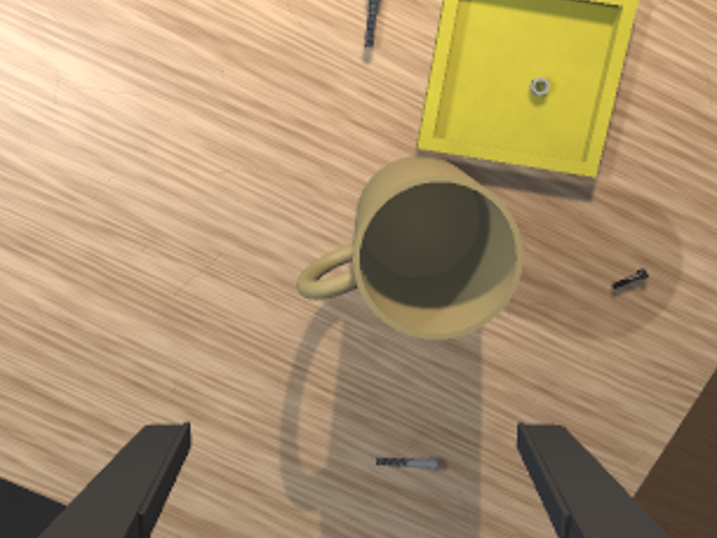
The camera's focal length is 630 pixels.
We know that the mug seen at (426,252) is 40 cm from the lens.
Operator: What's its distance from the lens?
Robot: 40 cm.
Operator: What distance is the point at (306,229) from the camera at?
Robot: About 40.1 cm.
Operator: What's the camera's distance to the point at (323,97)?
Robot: About 37.9 cm.
